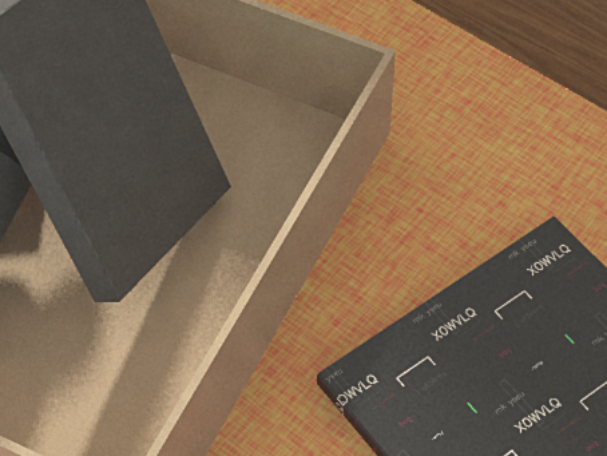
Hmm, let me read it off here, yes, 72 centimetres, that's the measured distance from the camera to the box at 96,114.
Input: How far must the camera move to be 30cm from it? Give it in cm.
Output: 42cm.
